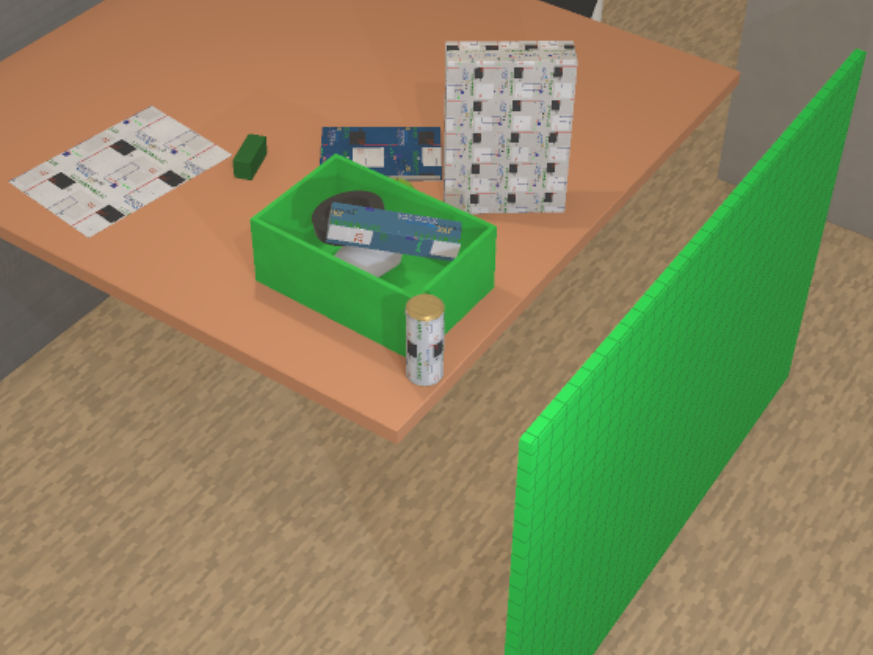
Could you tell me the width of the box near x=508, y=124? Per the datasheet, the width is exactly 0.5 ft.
0.5 ft.

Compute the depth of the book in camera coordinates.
Around 6.2 ft.

